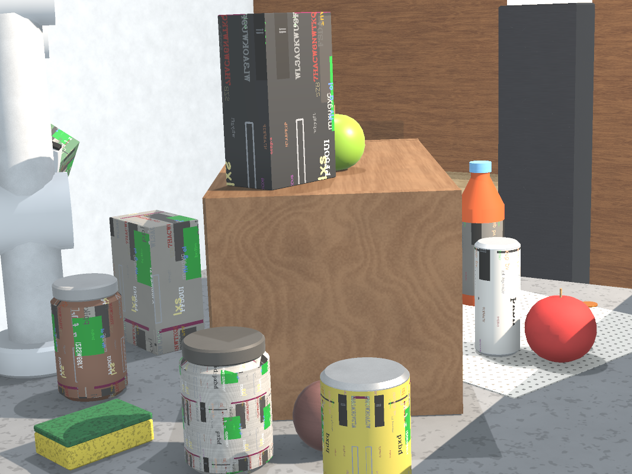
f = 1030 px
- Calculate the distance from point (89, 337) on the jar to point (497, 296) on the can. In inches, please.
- 18.1 inches.
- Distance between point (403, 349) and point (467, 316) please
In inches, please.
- 14.6 inches.
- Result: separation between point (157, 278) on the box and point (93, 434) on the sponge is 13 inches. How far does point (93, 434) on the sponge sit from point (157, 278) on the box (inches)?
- 13 inches.
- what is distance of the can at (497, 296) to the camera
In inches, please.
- 47.9 inches.
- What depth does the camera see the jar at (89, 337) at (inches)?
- 44.2 inches.
